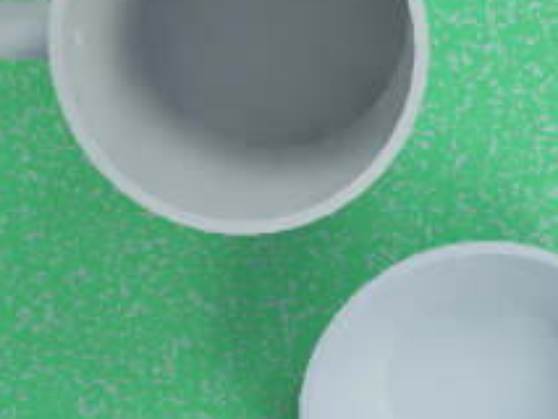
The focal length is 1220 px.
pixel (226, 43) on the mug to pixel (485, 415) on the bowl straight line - 14 centimeters
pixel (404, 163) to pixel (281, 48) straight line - 5 centimeters
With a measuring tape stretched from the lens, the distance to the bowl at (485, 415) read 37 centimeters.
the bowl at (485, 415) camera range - 37 centimeters
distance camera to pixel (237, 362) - 38 centimeters
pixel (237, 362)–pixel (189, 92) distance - 8 centimeters
